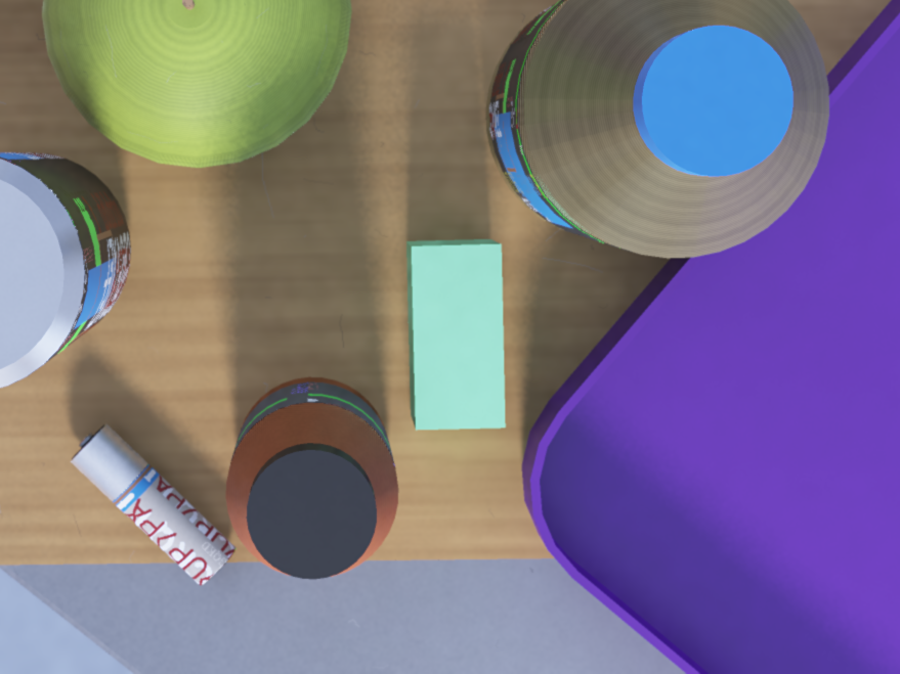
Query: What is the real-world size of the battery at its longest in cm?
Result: 5.1 centimetres
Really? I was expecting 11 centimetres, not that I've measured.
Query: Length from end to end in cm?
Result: 5.1 centimetres
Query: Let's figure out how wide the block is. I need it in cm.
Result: 2.4 centimetres
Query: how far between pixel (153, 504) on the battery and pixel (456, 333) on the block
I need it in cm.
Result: 9.6 centimetres
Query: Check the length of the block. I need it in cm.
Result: 4.9 centimetres
